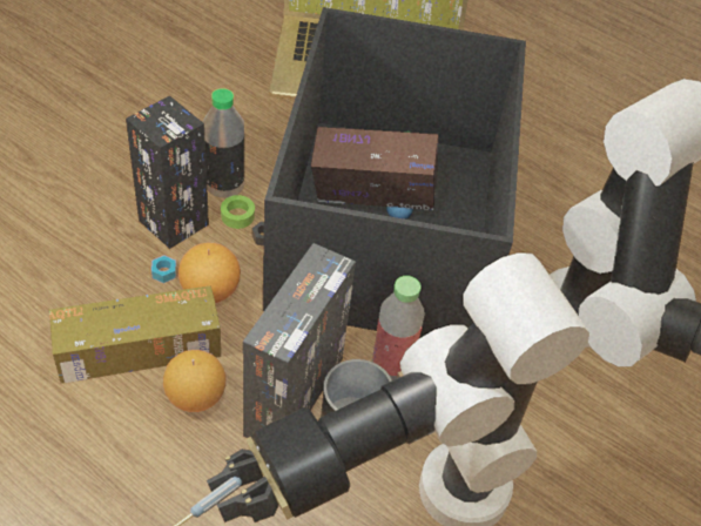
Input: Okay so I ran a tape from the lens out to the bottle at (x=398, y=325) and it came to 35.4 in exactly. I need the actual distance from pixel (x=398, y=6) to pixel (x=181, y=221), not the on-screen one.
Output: 18.9 in
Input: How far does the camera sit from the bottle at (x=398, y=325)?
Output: 35.4 in
